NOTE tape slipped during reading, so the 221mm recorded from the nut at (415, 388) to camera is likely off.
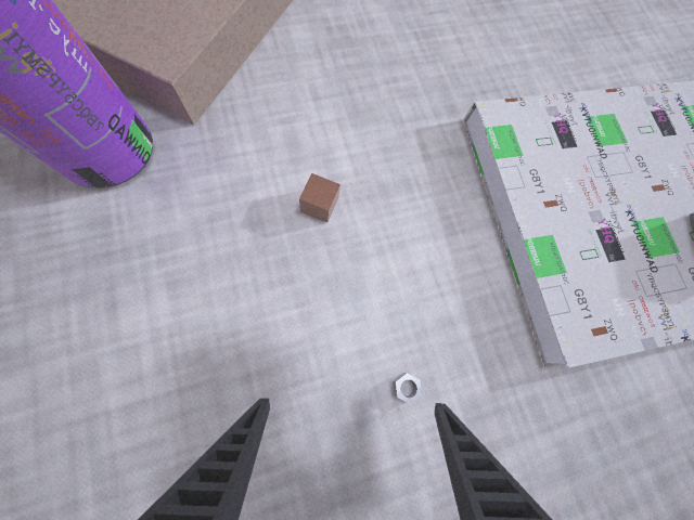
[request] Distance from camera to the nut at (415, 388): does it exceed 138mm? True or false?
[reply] True
